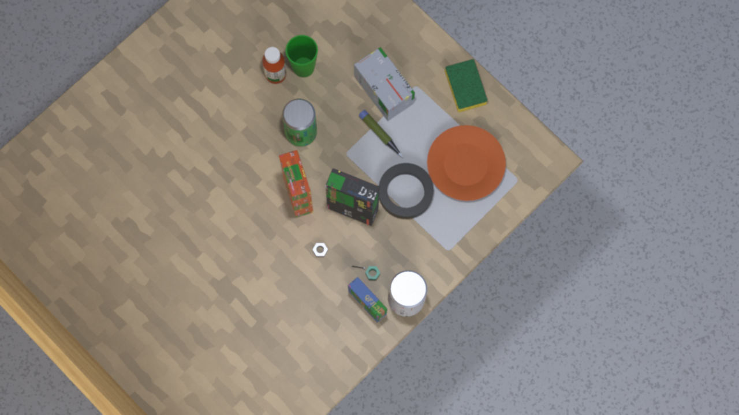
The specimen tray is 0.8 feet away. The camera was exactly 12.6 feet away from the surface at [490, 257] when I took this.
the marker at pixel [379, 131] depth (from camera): 10 feet
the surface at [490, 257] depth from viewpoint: 12.6 feet
